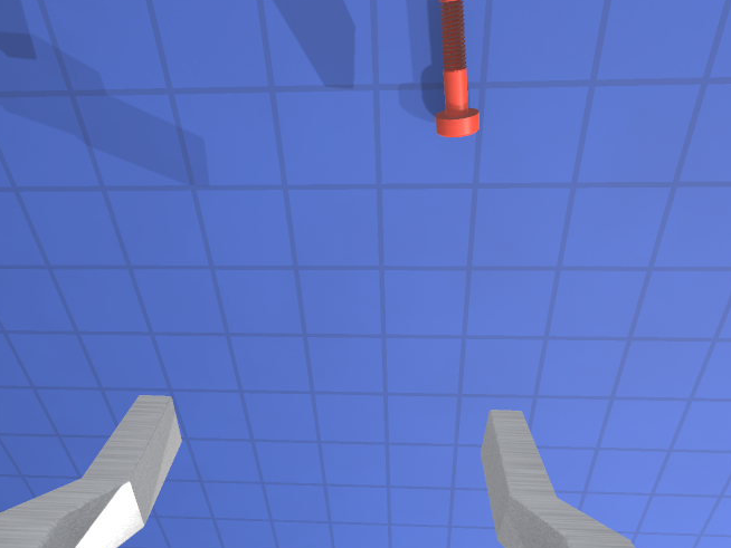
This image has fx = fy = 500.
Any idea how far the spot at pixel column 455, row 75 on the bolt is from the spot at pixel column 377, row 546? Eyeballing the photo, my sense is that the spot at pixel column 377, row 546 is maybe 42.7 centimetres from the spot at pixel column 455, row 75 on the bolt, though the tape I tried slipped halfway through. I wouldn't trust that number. 29.6 centimetres.
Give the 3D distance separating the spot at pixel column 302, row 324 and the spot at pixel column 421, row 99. 11.5 centimetres.
